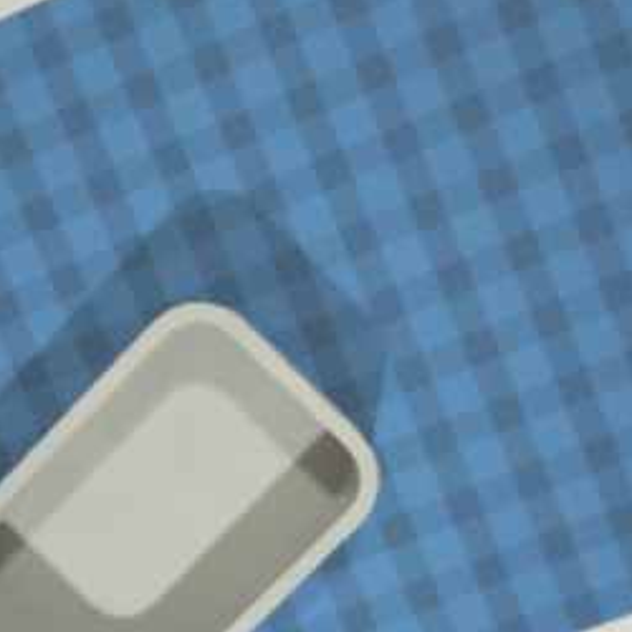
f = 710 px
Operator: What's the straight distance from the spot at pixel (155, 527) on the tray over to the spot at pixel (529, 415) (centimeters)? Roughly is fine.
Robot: roughly 16 centimetres
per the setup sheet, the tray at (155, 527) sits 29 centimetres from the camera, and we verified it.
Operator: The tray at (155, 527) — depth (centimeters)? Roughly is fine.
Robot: 29 centimetres
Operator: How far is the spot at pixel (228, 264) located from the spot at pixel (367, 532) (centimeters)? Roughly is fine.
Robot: roughly 13 centimetres
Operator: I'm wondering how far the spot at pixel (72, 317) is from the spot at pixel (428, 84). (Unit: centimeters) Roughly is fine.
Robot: roughly 17 centimetres
